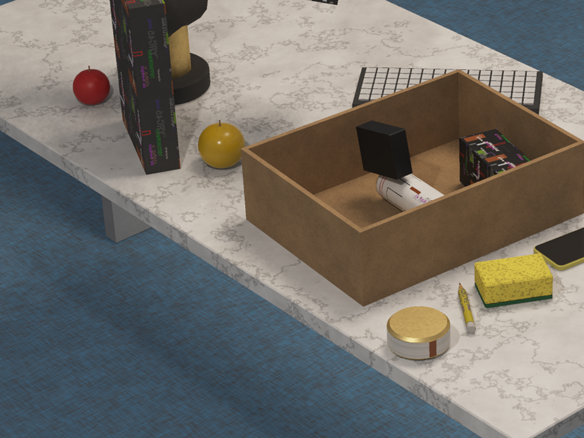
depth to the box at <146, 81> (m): 3.14
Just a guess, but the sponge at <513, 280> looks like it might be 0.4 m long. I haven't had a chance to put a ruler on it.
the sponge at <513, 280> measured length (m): 0.11
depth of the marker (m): 2.85
